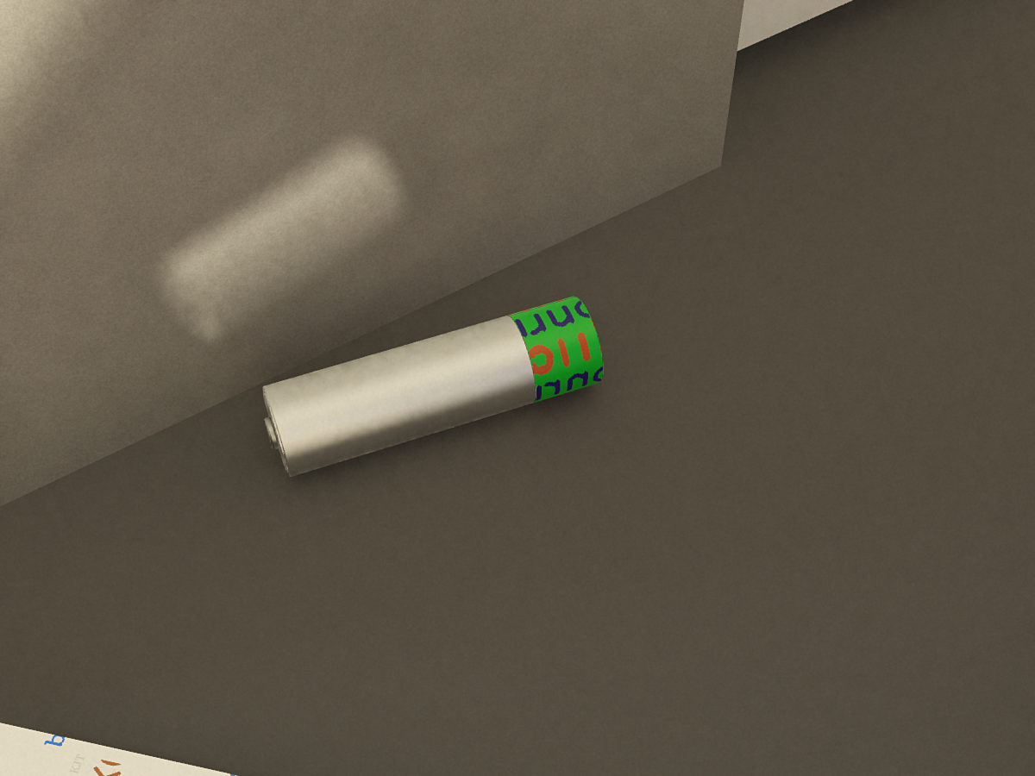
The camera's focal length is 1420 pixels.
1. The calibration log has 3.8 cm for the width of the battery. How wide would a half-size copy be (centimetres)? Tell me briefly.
That would be 1.9 cm.
